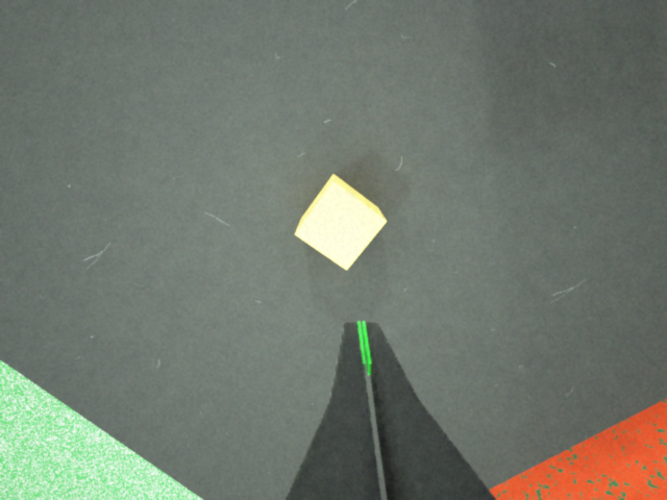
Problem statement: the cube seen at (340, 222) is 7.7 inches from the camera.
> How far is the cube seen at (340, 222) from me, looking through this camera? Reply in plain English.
The distance between the lens and the cube seen at (340, 222) is 7.7 inches.
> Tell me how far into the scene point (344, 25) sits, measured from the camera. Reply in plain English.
Relative to the camera, point (344, 25) sits at a depth of 7.7 inches.
